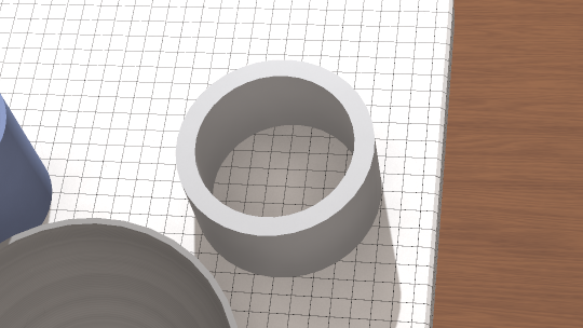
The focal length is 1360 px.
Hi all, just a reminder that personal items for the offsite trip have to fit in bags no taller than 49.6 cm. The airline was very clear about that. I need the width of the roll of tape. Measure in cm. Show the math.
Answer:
Distance: about 63.5 cm
Edge pixels: (187, 199), (374, 137)
Size in the image = sqrt((374 - 187)^2 + (199 - 137)^2) = 197 px
Real size = distance * size in the image / focal length = 63.5 * 197 / 1360 = 9.2 cm
